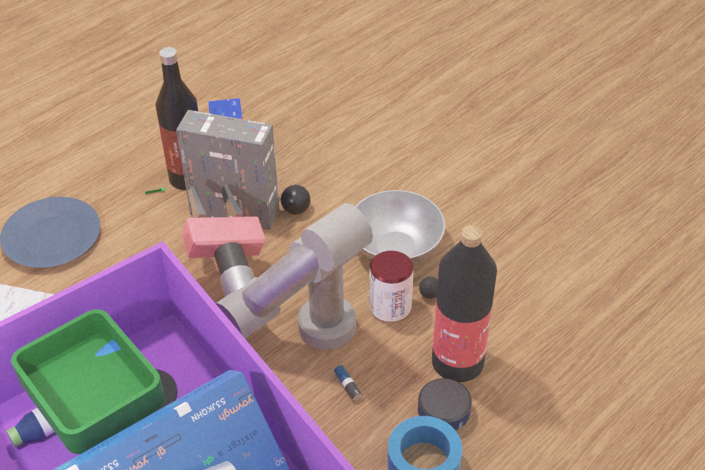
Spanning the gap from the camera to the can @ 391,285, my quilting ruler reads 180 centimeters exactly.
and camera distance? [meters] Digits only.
1.8
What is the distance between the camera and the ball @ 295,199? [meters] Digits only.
2.02
